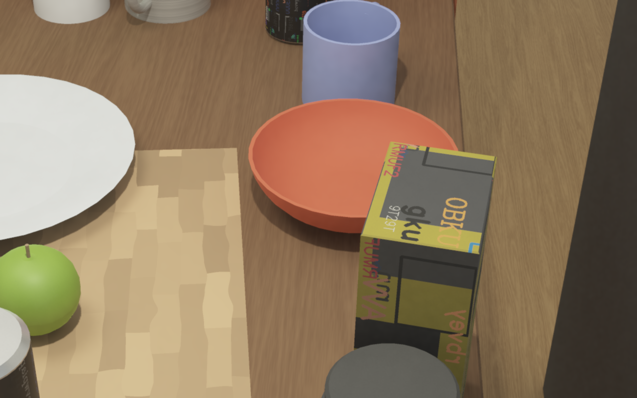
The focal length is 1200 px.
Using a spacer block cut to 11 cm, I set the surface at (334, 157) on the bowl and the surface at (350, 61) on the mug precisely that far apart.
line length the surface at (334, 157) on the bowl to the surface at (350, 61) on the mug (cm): 11
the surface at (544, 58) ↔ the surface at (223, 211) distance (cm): 213
